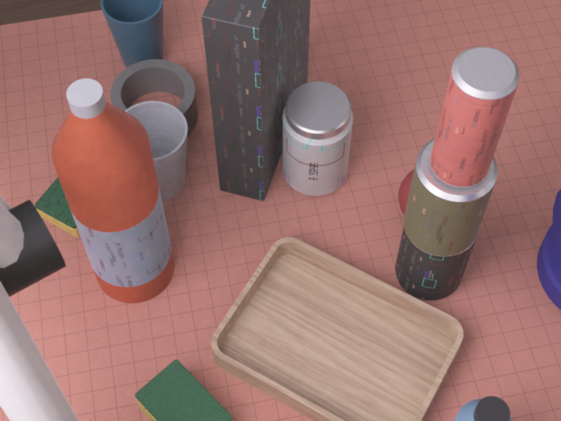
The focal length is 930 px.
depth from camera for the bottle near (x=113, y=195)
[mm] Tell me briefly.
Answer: I'd say 830 millimeters.
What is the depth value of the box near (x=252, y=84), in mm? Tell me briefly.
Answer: Around 901 millimeters.
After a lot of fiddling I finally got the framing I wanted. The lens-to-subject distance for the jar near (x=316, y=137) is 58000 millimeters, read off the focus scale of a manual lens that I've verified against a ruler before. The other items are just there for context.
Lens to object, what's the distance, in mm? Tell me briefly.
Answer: About 986 millimeters, going by the photo. Is 58000 millimeters a typo?
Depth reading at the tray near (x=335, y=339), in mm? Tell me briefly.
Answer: Approximately 988 millimeters.
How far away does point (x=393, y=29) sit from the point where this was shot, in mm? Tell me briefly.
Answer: It's about 1219 millimeters away.
